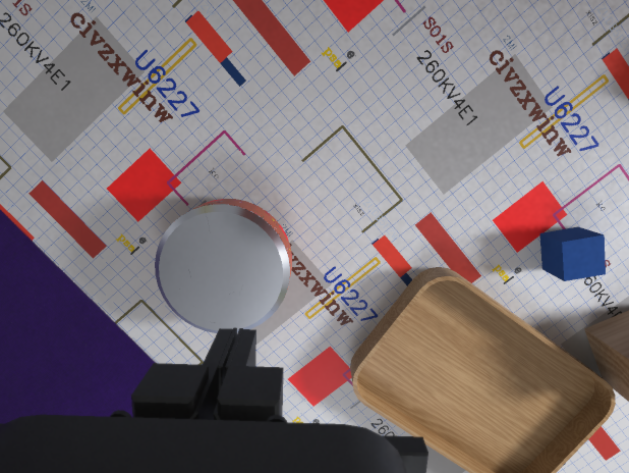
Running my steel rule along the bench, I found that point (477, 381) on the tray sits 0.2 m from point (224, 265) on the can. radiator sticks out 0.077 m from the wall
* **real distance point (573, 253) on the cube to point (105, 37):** 0.32 m.
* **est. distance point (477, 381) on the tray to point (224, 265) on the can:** 0.2 m.
